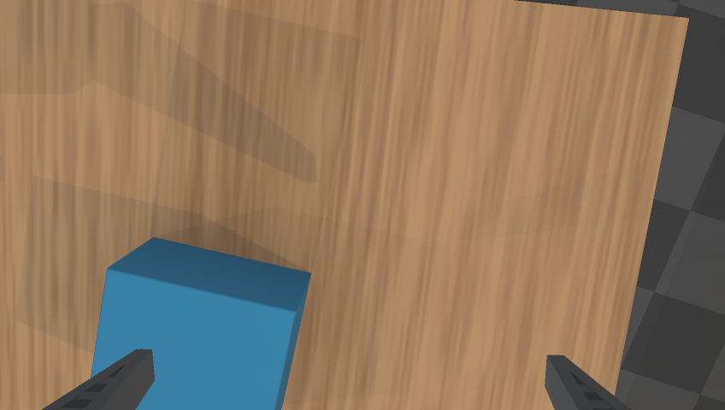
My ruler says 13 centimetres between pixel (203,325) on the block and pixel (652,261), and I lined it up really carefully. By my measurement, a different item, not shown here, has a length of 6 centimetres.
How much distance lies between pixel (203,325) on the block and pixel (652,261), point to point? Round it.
13 centimetres
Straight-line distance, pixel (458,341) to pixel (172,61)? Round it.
12 centimetres
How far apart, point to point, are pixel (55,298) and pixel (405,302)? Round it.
11 centimetres
